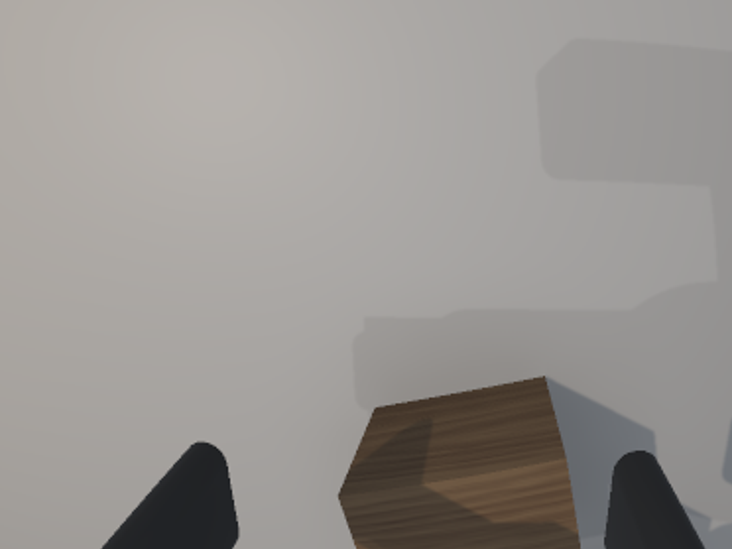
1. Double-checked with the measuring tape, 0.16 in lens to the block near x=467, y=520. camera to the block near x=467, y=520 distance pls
About 5.2 in, going by the photo. Is 0.16 in a typo?
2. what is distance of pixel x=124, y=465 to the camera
approx. 8.4 in
